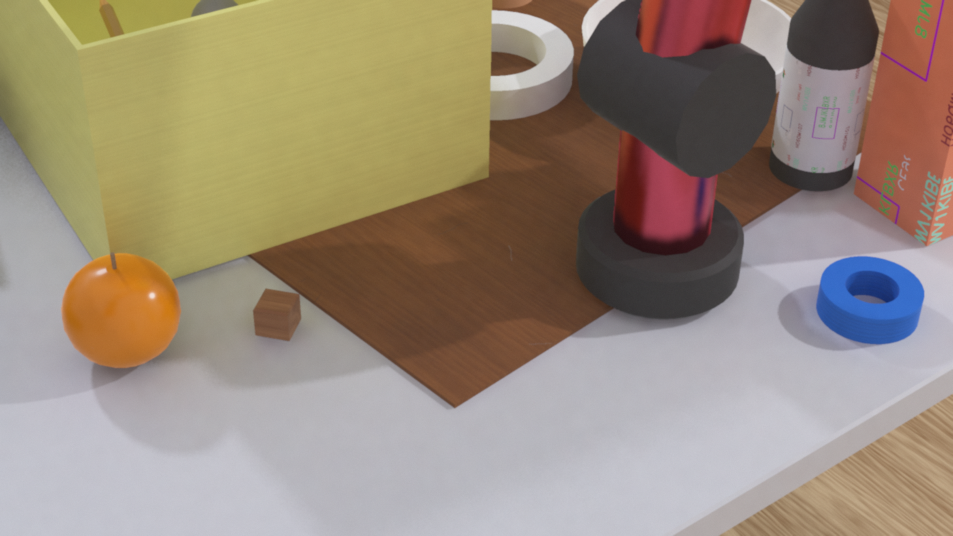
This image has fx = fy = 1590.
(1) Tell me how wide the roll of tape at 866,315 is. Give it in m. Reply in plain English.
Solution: 0.06 m, roughly.
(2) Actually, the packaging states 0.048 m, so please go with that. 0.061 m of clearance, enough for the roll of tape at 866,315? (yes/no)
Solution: Yes.
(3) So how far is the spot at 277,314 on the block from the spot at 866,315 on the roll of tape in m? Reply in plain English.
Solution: Straight line: 0.275 m.
